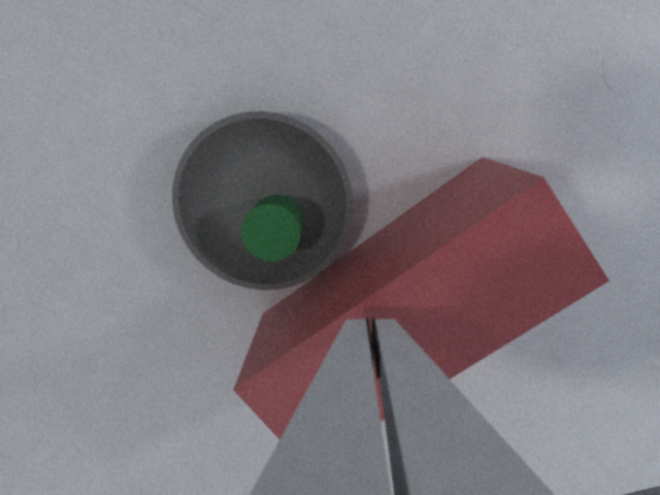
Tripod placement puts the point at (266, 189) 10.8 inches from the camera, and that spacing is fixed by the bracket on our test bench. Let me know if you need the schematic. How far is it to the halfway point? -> 5.4 inches.
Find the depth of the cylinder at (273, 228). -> 9.9 inches.
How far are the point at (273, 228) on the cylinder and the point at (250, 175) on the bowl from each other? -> 1.7 inches.
